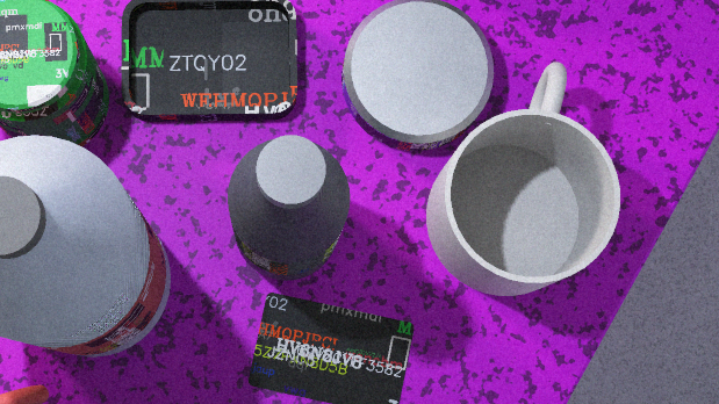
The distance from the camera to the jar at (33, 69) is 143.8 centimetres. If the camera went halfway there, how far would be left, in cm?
Going by the figure you gave, it's 71.9 centimetres.
